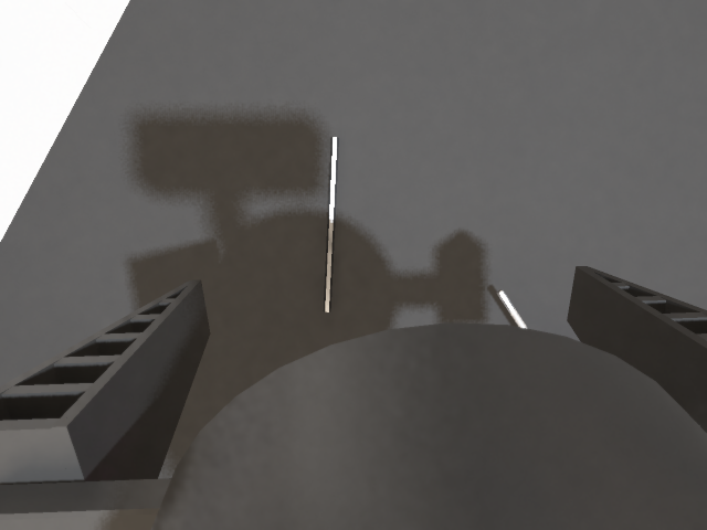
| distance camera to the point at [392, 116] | 204 millimeters |
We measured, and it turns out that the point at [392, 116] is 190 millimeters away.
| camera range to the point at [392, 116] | 190 millimeters |
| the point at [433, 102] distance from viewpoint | 189 millimeters |
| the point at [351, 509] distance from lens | 30 millimeters |
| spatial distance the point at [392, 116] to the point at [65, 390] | 152 millimeters |
